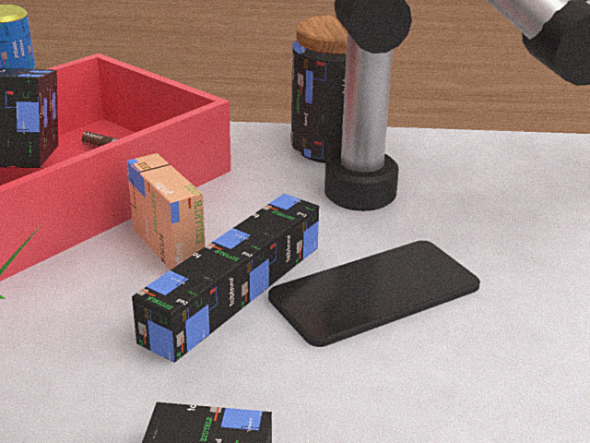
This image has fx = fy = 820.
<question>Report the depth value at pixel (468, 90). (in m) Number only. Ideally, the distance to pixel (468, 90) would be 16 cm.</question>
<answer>2.794</answer>
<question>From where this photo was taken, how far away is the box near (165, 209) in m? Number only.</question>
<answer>0.644</answer>
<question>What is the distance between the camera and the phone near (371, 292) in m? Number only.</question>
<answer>0.637</answer>
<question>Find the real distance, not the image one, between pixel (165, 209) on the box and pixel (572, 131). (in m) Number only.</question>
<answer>2.119</answer>
